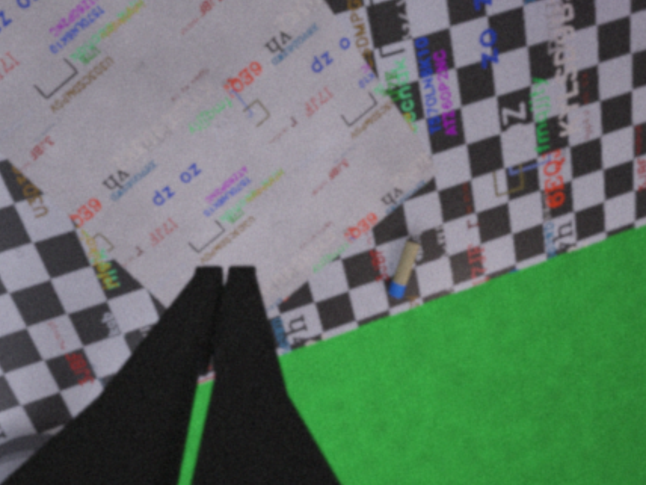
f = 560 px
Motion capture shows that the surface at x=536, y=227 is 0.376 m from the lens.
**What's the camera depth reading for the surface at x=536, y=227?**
0.376 m, as you mentioned.

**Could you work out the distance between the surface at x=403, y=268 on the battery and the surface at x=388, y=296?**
I get 0.025 m.

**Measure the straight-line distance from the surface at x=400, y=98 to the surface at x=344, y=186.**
Straight line: 0.059 m.

